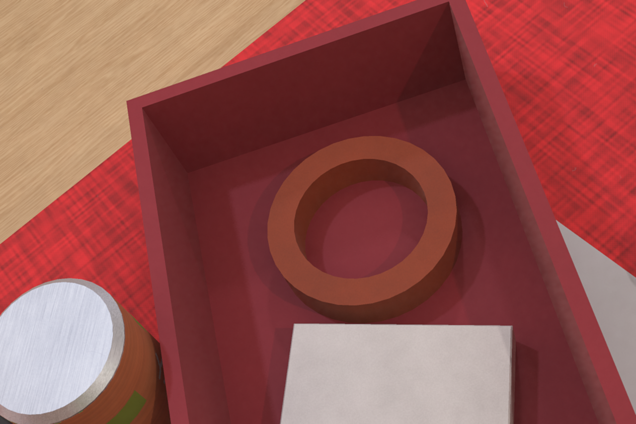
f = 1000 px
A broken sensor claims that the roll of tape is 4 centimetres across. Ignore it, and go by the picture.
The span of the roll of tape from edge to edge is 11 centimetres.
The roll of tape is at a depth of 58 centimetres.
